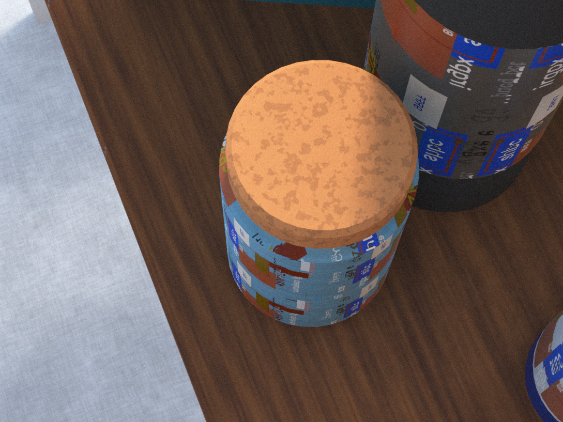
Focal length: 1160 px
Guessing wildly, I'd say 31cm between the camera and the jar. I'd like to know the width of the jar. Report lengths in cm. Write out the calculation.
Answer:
Distance: about 38.4 cm
Edges: (219, 161), (405, 223)
Size in the image = sqrt((405 - 219)^2 + (223 - 161)^2) = 196 px
Actual size = distance * size in the image / focal length = 38.4 * 196 / 1160 = 6.5 cm
